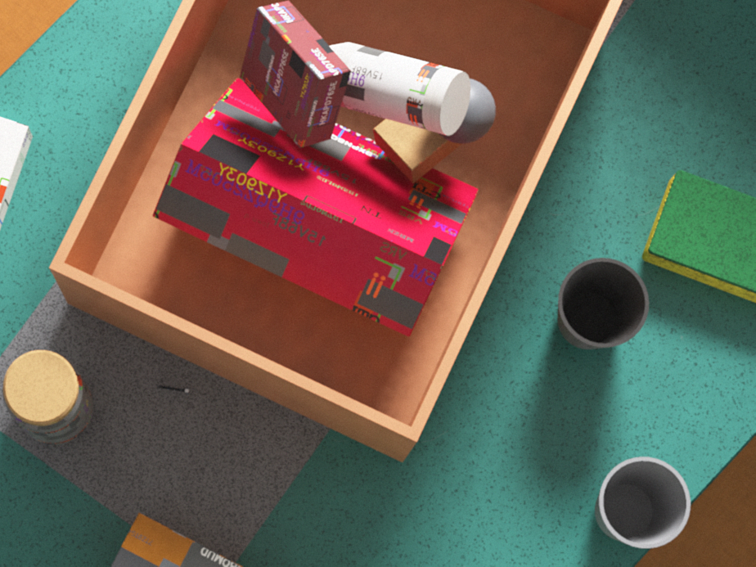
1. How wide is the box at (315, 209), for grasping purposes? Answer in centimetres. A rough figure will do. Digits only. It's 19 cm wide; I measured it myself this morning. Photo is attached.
19
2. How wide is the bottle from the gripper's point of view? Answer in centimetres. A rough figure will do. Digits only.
4
